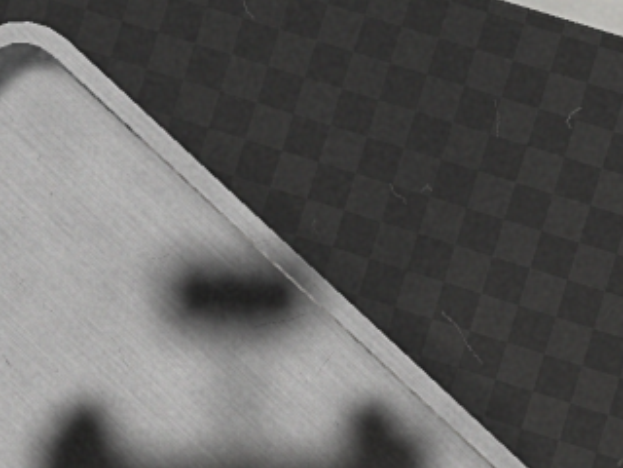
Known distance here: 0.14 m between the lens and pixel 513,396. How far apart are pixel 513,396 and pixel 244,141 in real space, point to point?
0.069 m
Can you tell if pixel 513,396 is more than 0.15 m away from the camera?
no
